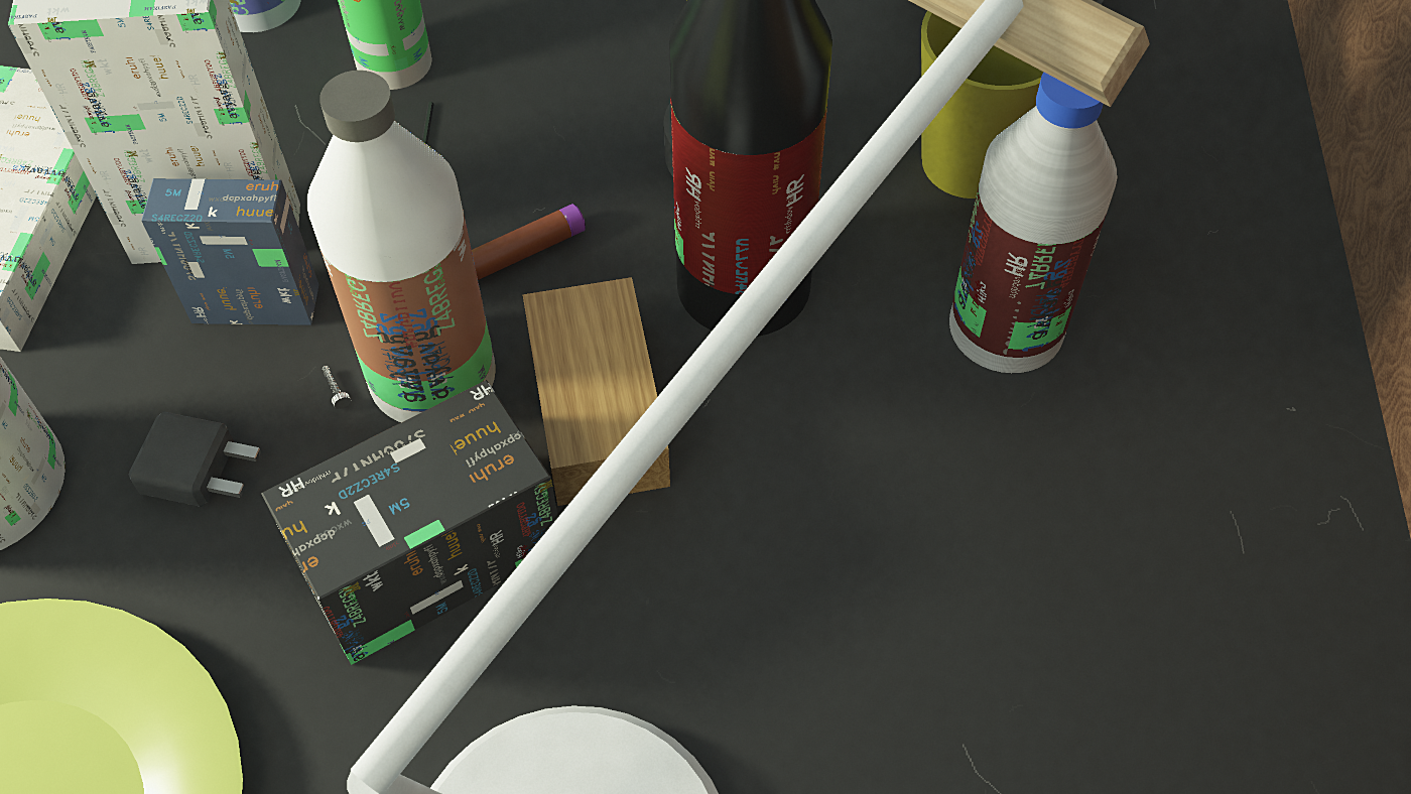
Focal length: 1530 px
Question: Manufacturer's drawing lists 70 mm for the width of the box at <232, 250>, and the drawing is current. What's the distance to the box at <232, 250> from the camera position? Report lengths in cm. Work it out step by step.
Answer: True size = 7.0 cm (your figure)
Opposite edges: (156, 250), (306, 252)
Size in pixels = sqrt((306 - 156)**2 + (252 - 250)**2) = 150 px
Distance from the camera = focal length * true size / size in pixels = 1530 * 7.0 / 150 = 71.4 cm
